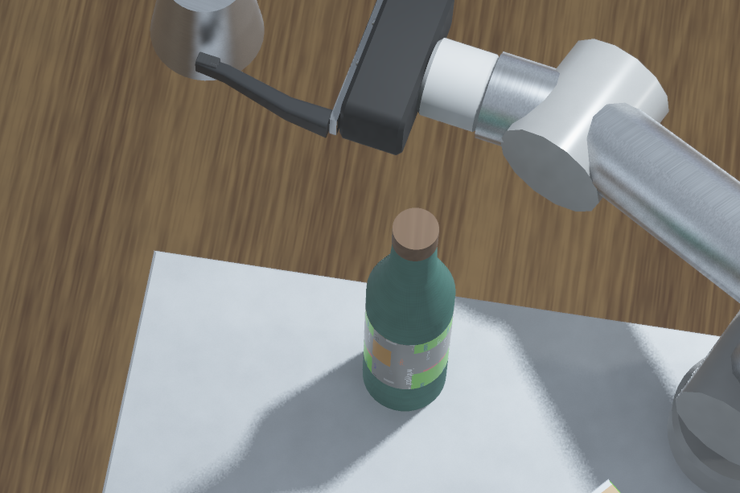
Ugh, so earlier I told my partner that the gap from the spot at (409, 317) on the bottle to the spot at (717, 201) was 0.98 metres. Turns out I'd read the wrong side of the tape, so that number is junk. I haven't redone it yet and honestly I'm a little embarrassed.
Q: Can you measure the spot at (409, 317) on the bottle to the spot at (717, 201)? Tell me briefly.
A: They're about 0.22 metres apart.
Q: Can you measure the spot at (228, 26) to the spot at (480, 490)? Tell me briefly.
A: Estimated: 0.37 metres.
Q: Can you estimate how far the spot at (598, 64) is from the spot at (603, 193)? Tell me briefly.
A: Approximately 0.09 metres.
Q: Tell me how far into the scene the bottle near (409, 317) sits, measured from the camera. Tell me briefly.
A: The bottle near (409, 317) sits about 1.83 metres away.
